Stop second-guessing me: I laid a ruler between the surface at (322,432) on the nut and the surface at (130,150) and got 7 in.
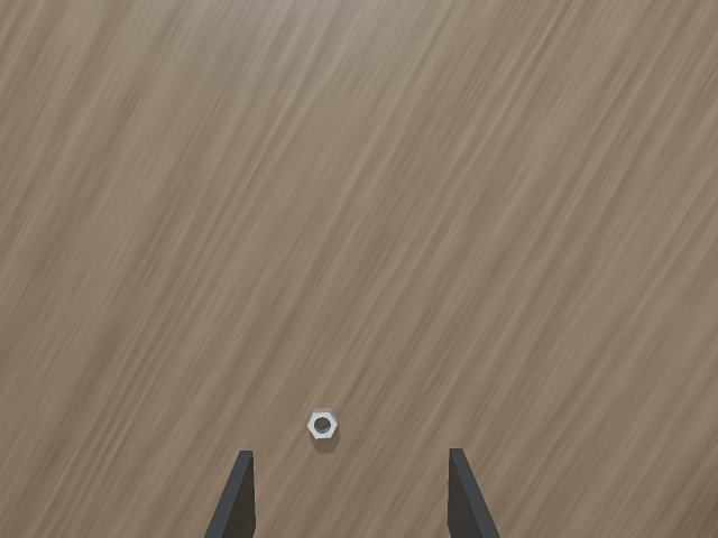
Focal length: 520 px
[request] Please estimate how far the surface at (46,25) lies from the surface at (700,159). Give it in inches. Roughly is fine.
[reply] ~14 in
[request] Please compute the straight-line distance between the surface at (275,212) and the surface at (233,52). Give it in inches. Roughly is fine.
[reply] ~3 in
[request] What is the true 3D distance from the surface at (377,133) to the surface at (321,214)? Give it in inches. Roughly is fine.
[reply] ~2 in
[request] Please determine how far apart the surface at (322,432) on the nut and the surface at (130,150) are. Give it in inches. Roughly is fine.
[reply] 7 in
